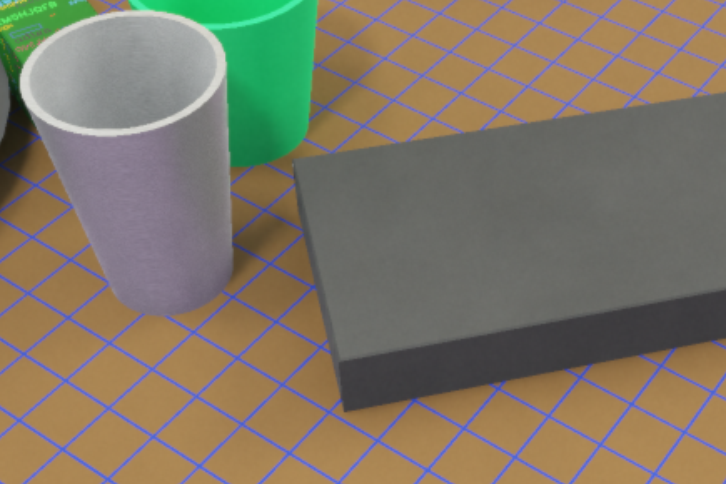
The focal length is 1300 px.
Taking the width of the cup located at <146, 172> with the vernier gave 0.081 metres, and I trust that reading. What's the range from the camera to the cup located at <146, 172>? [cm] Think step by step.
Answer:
Real span = 8.1 cm (your figure)
Edges: (68, 197), (227, 123)
Span in pixels = sqrt((227 - 68)^2 + (197 - 123)^2) = 175 px
Depth = focal length * real span / span in pixels = 1300 * 8.1 / 175 = 60.2 cm
